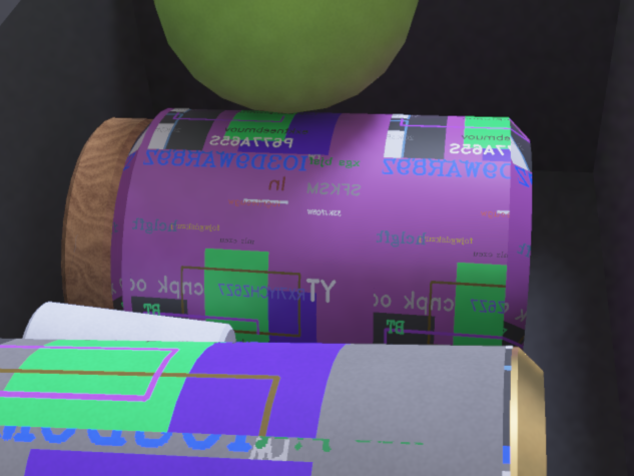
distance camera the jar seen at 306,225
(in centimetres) 25.6
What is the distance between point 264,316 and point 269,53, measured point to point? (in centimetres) 6.9
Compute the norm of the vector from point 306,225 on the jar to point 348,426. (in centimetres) 11.4
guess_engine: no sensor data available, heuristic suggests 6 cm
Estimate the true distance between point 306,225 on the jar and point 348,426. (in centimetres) 11.4
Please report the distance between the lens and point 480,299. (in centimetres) 24.9
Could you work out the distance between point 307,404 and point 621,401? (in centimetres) 17.7
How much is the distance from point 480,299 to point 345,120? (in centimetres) 6.7
